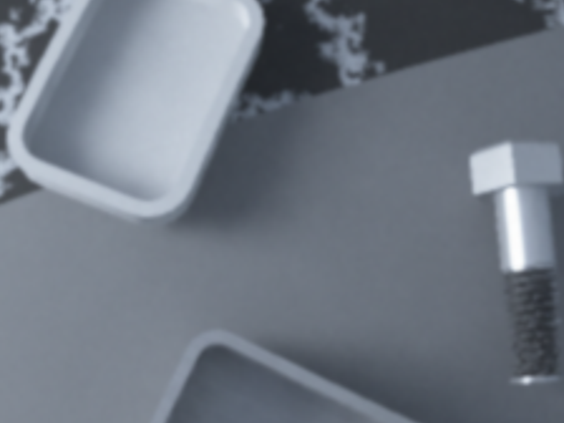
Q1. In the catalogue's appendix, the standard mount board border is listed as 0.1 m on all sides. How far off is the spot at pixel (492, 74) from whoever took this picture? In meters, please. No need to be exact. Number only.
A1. 0.28

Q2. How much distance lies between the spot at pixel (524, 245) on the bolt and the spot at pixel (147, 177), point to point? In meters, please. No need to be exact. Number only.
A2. 0.13

